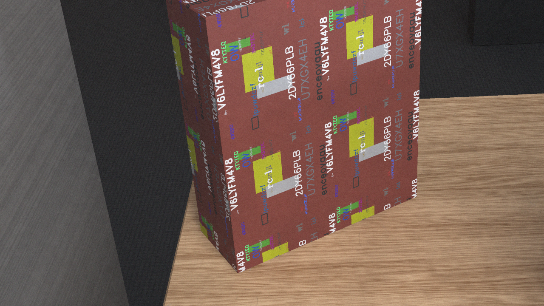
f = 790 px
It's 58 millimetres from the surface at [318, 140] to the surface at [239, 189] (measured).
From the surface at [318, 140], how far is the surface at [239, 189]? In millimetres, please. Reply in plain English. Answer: The distance from the surface at [318, 140] to the surface at [239, 189] is 58 millimeters.
